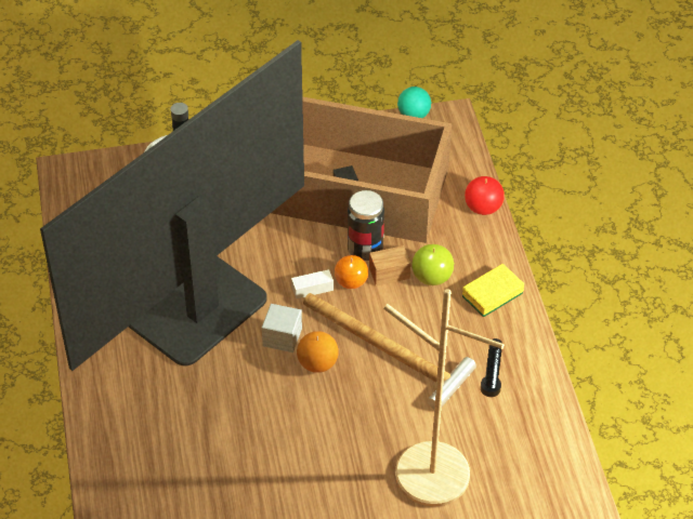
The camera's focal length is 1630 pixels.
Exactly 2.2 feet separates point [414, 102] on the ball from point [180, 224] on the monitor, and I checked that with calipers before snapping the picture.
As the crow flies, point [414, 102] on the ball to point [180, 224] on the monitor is 2.2 feet.
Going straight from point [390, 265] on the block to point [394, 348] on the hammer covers 0.6 feet.
